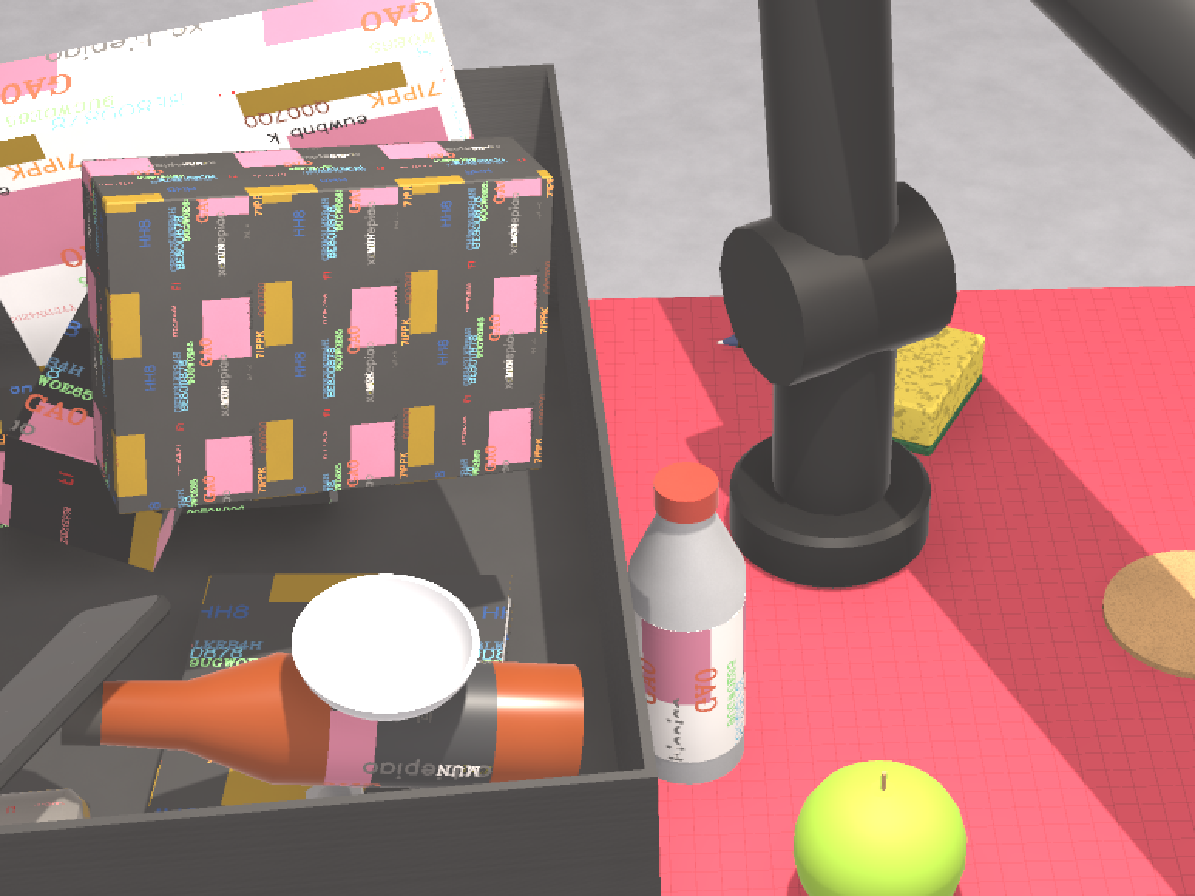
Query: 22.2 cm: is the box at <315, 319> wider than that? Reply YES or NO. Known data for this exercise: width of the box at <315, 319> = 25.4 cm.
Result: YES.
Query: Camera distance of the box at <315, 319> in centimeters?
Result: 134.7 cm.
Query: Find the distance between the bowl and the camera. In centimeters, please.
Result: 134.3 cm.
